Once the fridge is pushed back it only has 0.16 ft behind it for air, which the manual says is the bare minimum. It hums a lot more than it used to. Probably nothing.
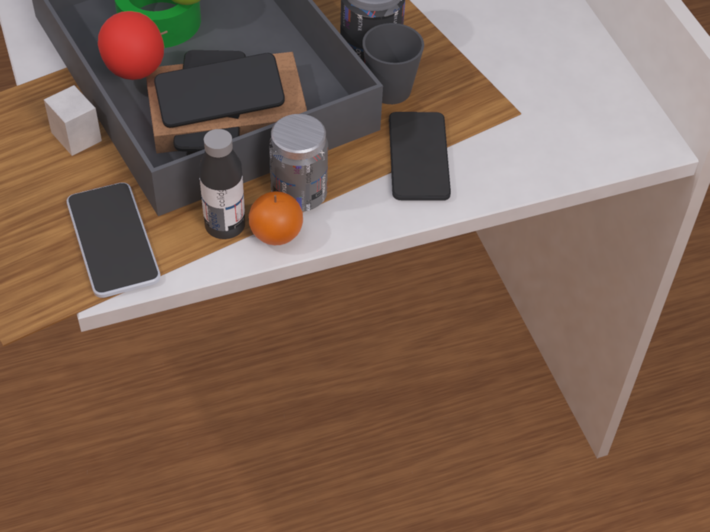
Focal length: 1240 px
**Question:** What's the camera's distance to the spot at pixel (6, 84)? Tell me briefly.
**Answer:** Roughly 8.5 ft from the viewpoint.

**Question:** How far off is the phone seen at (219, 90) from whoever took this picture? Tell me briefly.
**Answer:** 4.9 ft, roughly.

